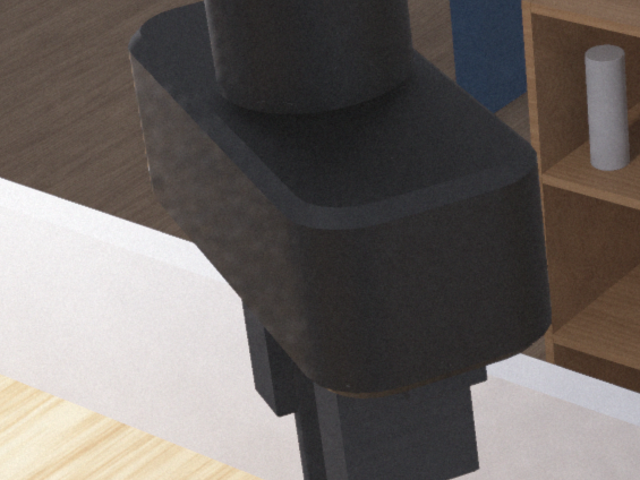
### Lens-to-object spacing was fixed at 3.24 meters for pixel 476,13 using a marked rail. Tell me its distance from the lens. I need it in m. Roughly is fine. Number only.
3.24

